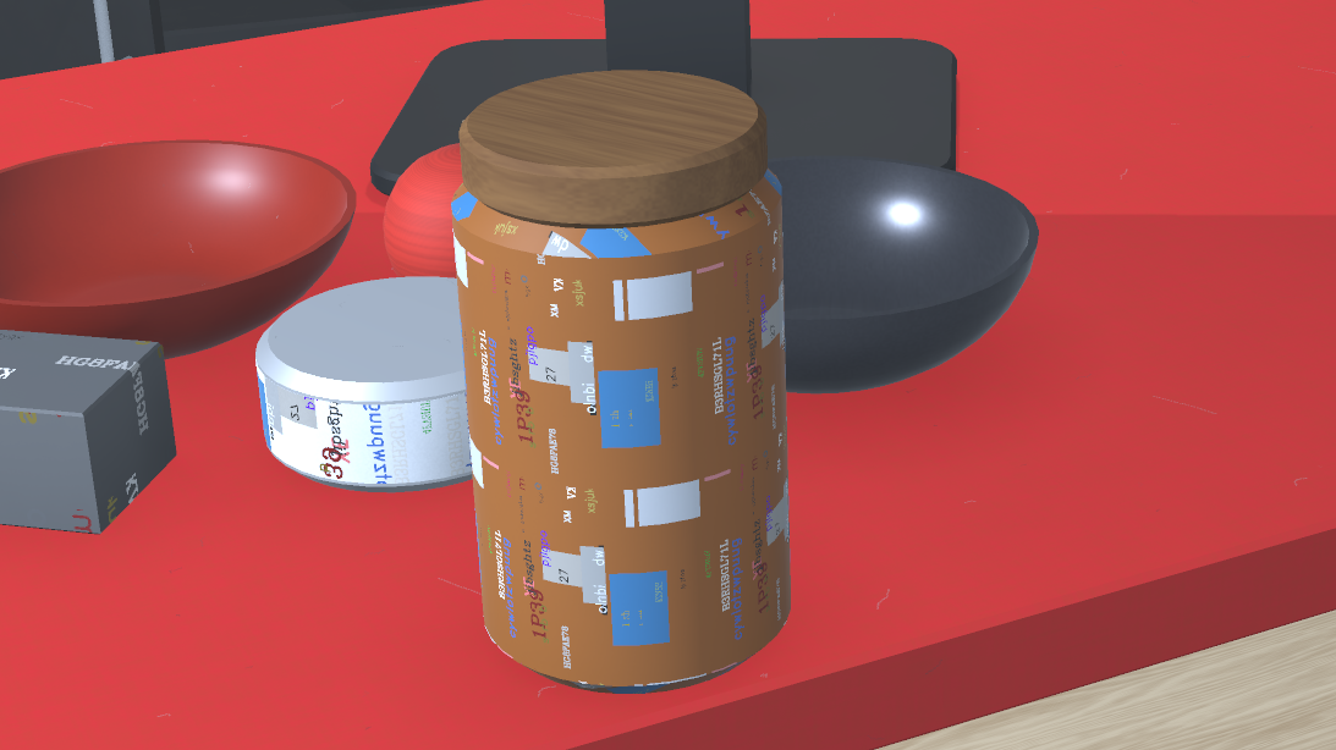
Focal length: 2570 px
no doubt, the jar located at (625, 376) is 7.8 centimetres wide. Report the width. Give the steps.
Physical span = 7.8 cm (given)
There's nothing to calculate: the width is 7.8 cm.
